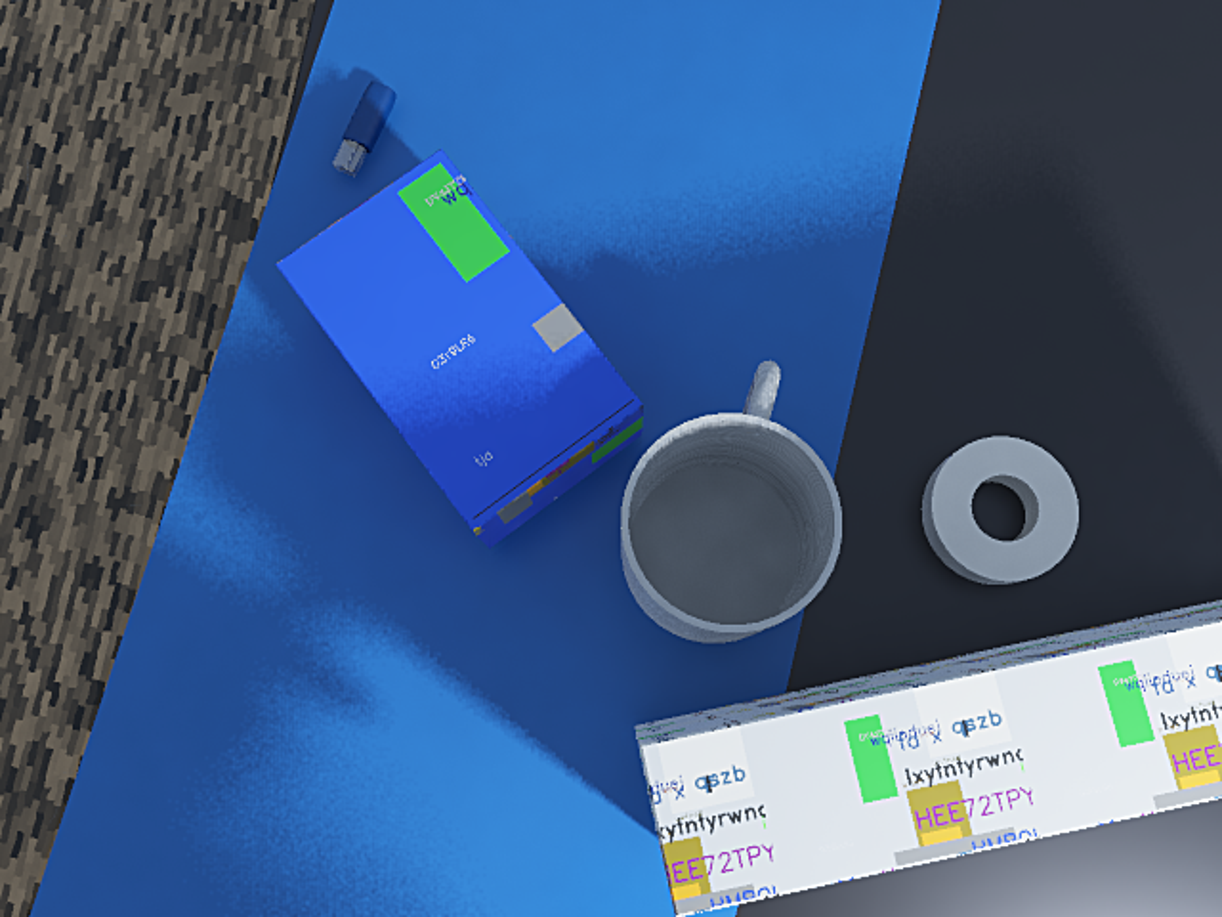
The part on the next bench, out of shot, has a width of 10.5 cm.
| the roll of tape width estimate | 7.2 cm |
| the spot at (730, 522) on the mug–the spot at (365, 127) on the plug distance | 27.5 cm |
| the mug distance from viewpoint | 57.1 cm |
